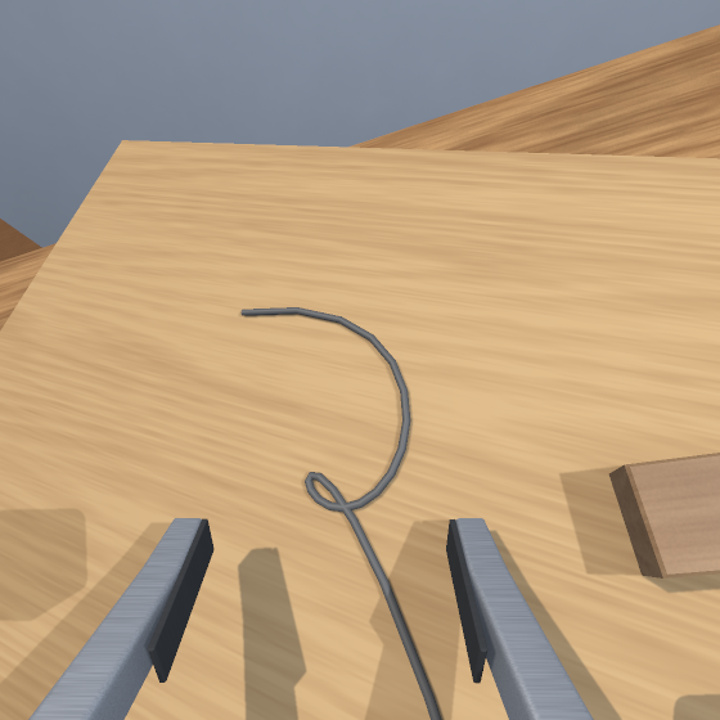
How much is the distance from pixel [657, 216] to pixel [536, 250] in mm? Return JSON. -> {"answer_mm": 46}
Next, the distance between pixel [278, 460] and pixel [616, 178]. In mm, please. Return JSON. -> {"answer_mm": 180}
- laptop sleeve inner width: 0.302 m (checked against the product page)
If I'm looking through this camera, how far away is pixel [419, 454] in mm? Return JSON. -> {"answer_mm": 156}
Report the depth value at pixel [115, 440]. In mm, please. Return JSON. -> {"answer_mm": 191}
